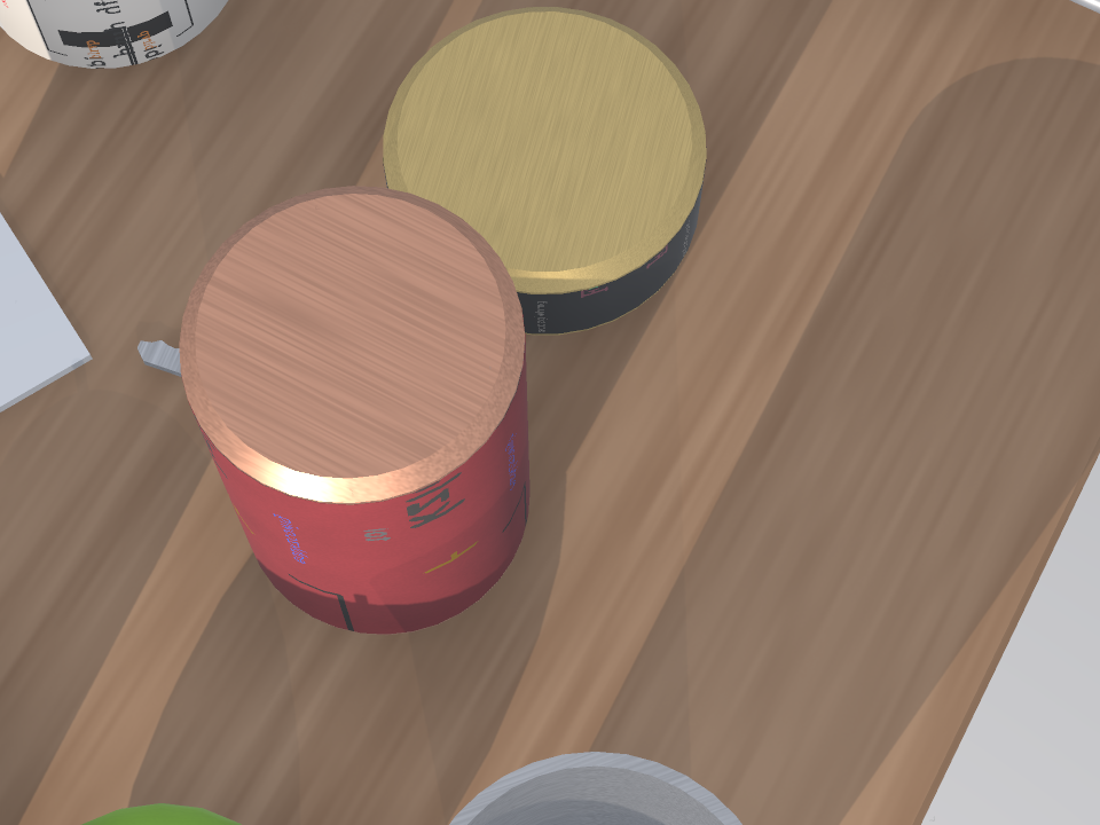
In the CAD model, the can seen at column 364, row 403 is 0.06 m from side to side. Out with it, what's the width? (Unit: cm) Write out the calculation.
Actual size = 6.0 cm (as stated)
So the width is 6.0 cm.
